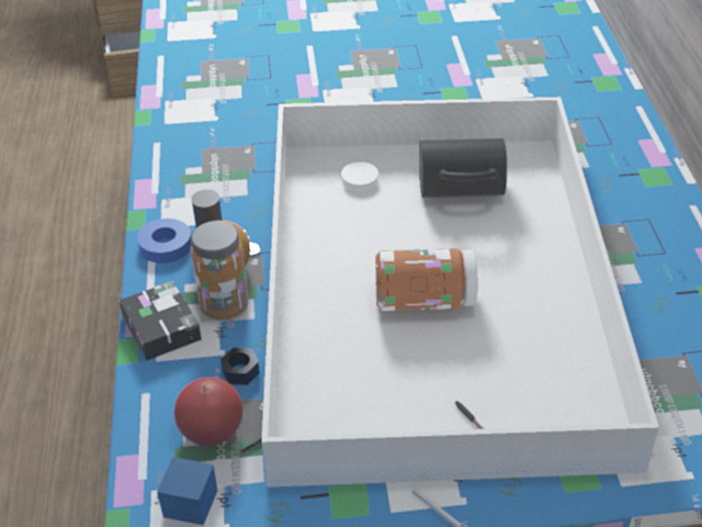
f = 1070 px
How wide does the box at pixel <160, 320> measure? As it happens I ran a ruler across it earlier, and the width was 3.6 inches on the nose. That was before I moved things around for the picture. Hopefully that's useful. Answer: 3.6 inches
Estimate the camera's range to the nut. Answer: About 61.8 inches
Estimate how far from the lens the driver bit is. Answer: About 54.4 inches
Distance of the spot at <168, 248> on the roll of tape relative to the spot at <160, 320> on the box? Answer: About 6.9 inches
